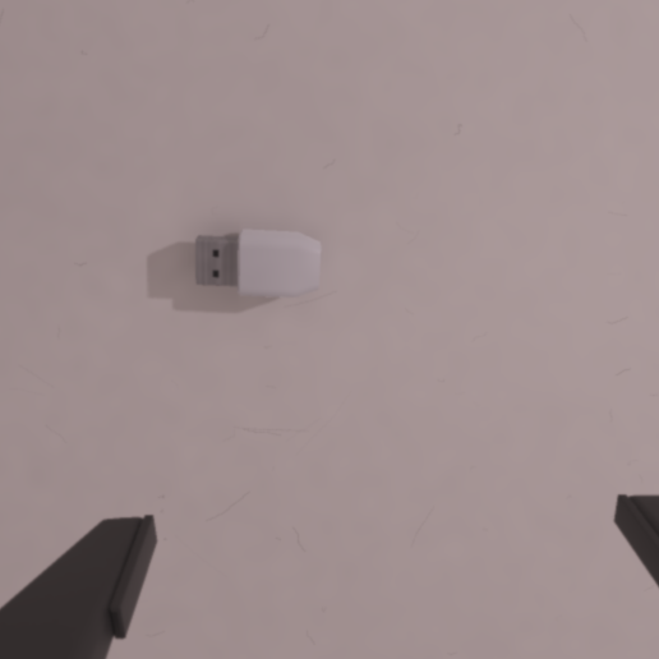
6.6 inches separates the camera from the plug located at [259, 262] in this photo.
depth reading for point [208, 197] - 6.8 inches
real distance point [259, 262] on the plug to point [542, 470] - 4.4 inches
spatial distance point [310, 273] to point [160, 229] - 1.7 inches
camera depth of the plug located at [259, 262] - 6.6 inches
